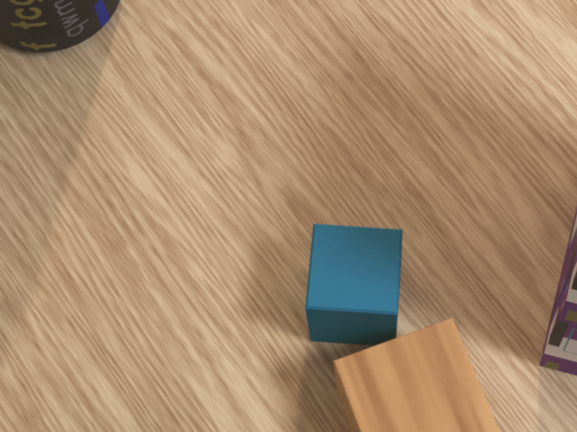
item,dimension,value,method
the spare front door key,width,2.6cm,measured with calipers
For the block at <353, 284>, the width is 3.4cm.
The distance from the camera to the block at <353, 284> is 48.2cm.
